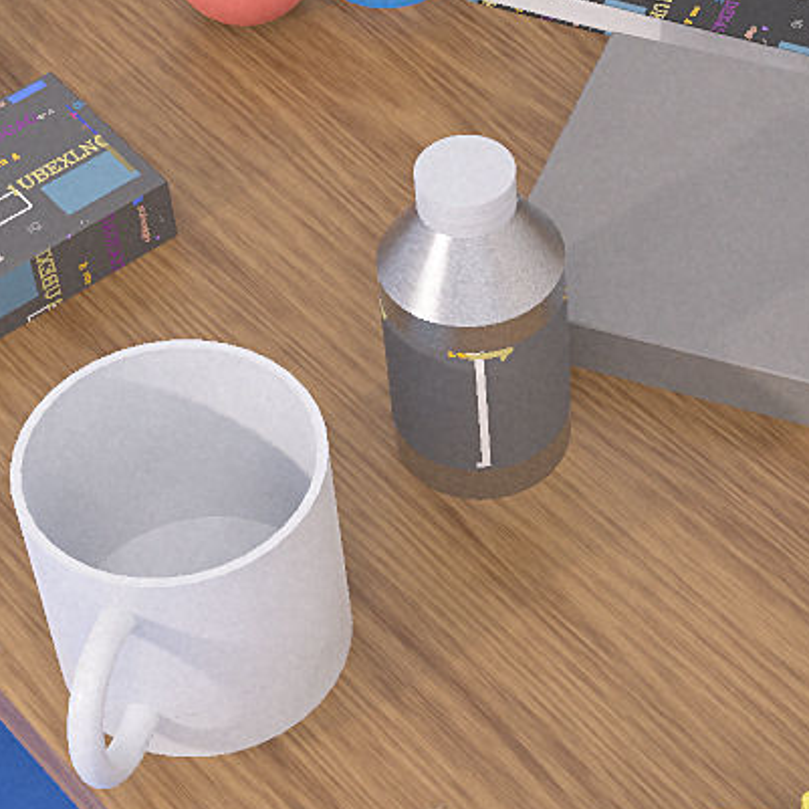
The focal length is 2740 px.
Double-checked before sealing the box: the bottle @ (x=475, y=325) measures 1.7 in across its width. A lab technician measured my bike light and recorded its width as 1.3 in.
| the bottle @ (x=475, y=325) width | 1.7 in. |
